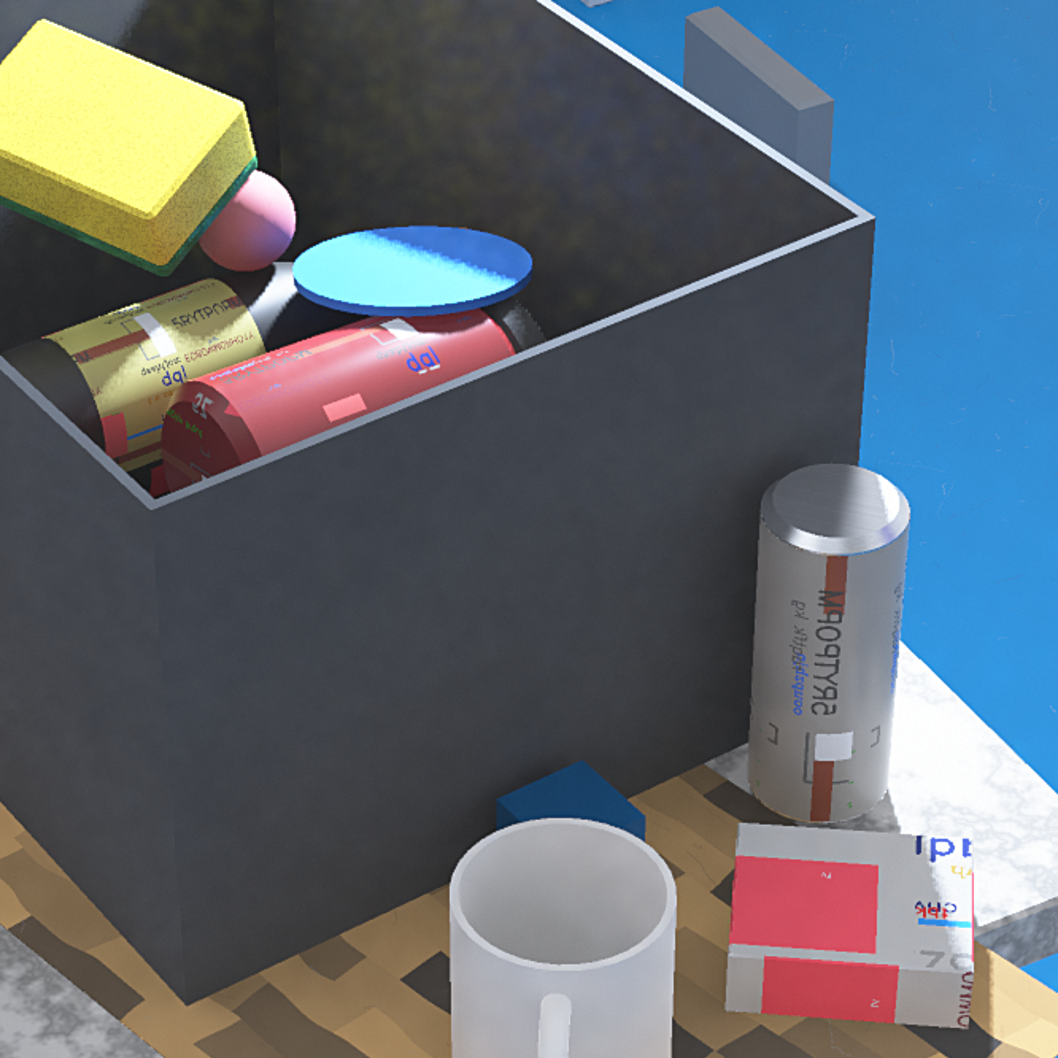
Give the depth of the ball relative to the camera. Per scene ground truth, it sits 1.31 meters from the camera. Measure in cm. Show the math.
Distance from the camera = 131.0 cm (your figure)
No estimate is needed, so the answer is 131.0 cm.
